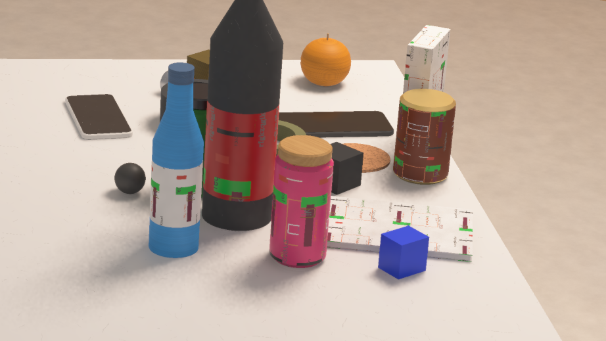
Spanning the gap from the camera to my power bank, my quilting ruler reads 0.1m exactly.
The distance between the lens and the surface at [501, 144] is 4.53m.
